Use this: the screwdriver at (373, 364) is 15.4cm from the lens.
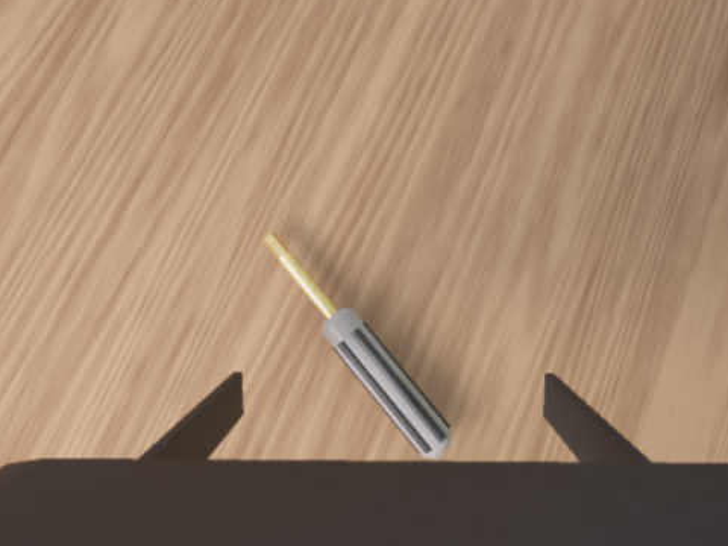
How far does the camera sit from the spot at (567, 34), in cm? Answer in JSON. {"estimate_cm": 19.2}
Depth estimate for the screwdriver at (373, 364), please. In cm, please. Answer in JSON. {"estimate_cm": 15.4}
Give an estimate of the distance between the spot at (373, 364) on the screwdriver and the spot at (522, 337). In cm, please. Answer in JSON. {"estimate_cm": 6.9}
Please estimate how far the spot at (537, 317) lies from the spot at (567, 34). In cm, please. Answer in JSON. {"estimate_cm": 13.9}
